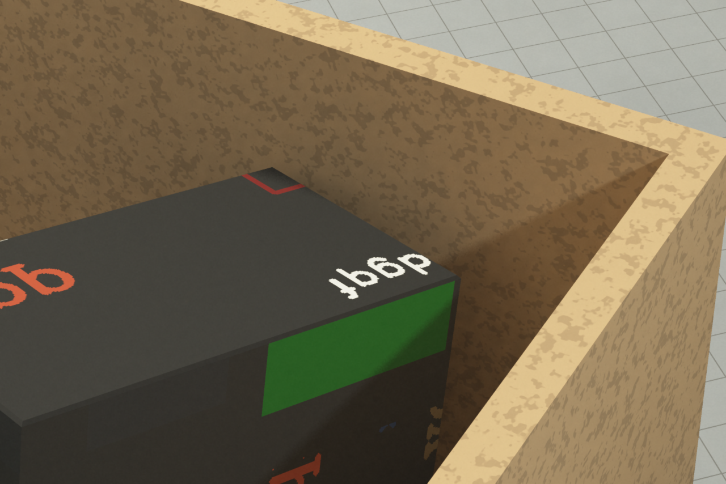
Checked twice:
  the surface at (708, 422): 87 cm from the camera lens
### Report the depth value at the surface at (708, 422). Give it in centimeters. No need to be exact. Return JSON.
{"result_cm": 87}

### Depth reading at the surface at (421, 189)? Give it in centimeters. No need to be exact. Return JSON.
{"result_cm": 70}

